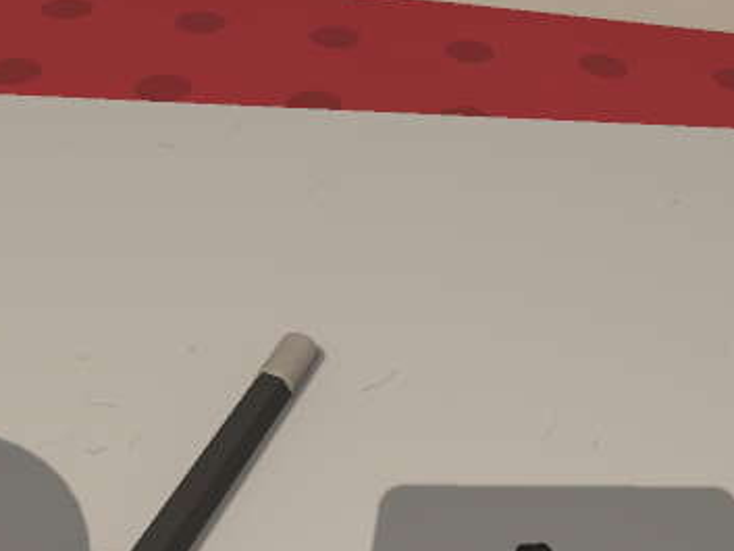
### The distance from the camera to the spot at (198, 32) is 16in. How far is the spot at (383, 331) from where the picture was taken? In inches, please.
Approximately 10.2in.

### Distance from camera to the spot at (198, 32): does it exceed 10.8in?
Yes.

